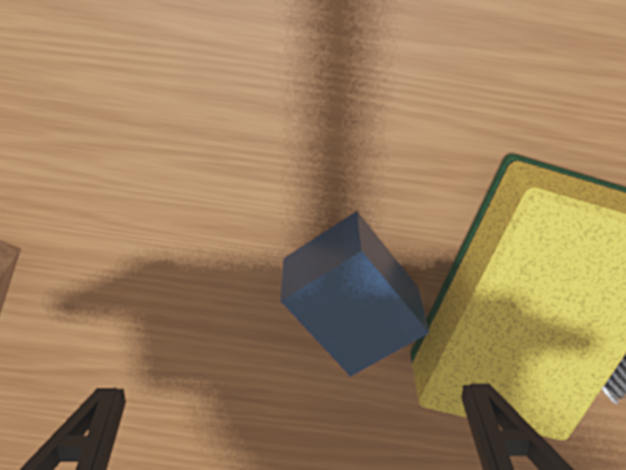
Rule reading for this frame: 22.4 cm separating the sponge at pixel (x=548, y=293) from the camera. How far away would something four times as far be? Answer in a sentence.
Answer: Going by the figure you gave, it's 89.6 cm.
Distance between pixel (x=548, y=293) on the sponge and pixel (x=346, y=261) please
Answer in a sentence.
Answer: The vector from pixel (x=548, y=293) on the sponge to pixel (x=346, y=261) has a length of 6.6 cm.
